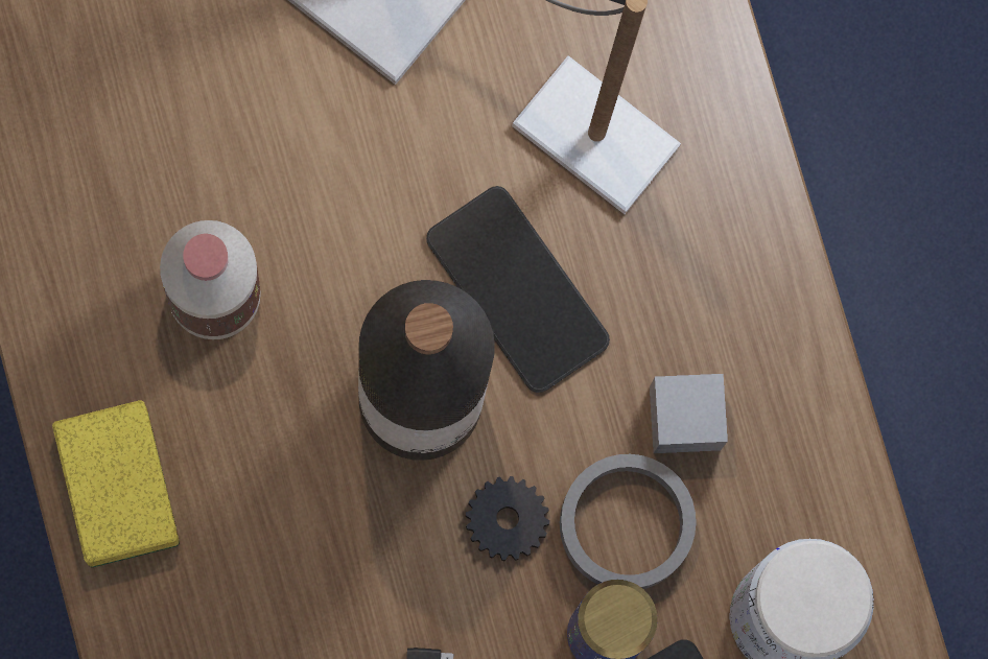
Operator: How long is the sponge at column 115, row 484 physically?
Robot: 0.11 m
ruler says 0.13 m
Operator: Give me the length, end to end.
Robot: 0.13 m
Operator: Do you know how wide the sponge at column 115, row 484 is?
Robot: 0.08 m
